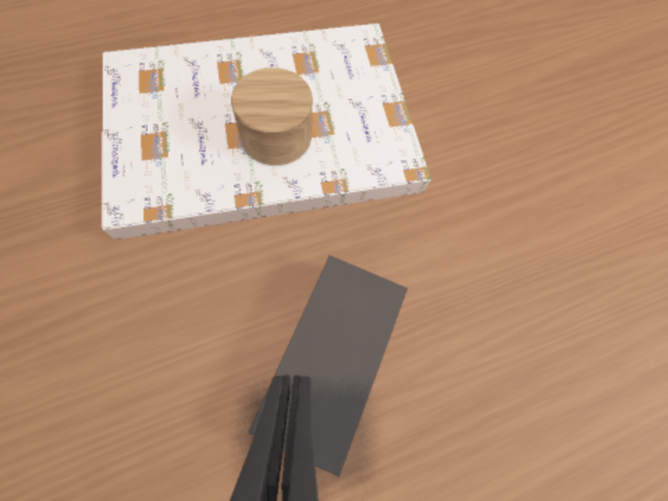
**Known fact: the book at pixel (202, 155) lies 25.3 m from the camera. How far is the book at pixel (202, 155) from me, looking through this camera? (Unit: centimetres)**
I think there's been a mix-up: it looks like 25.3cm, not 25.3 m.

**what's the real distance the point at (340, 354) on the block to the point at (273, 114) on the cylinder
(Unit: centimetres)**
I'd say 14.4cm.

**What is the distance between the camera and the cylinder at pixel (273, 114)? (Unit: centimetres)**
It's 22.3cm away.

